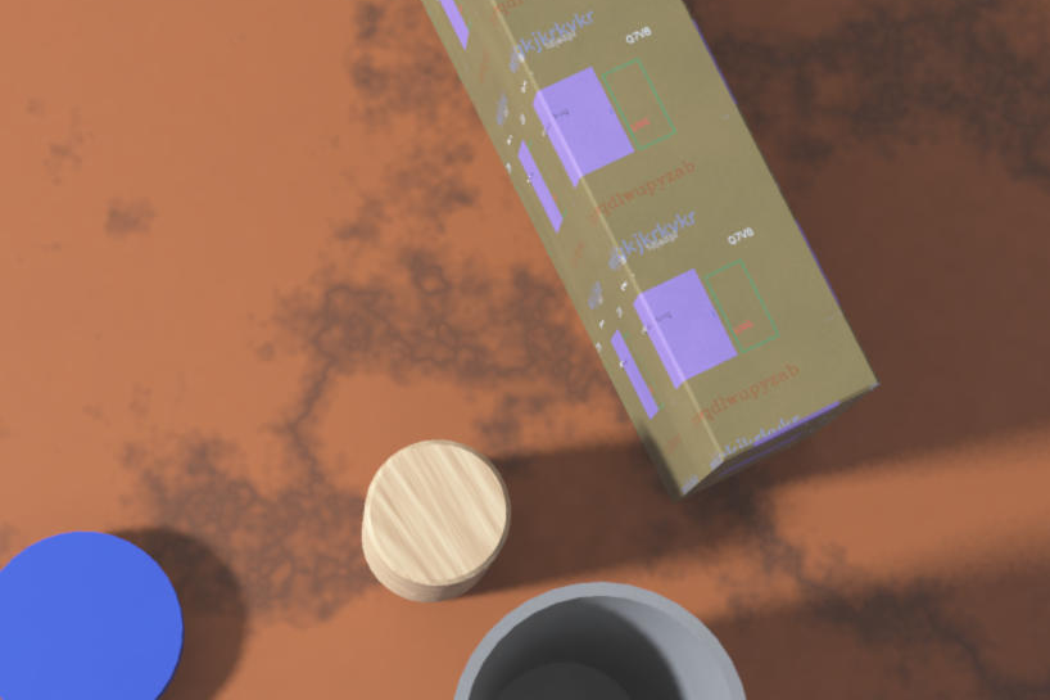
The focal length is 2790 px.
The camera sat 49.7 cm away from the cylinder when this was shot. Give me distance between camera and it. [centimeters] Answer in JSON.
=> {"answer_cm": 49.7}
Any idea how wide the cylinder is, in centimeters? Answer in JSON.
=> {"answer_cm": 2.6}
